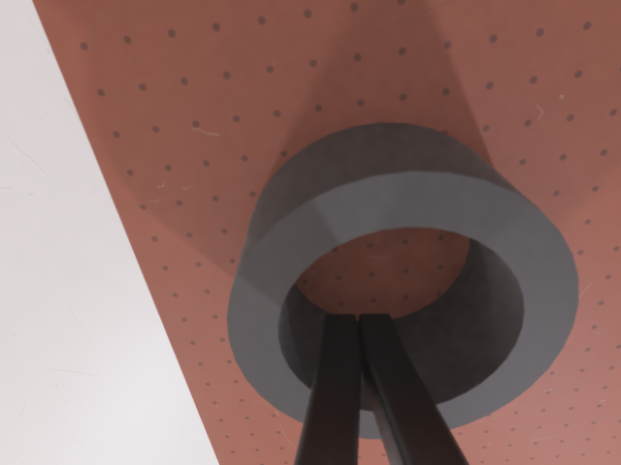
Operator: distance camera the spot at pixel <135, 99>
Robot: Around 13.9 centimeters.
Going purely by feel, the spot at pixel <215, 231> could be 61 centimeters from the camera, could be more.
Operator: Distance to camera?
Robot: I'd say 16.4 centimeters.
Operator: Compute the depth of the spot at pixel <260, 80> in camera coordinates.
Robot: Maybe 13.6 centimeters.
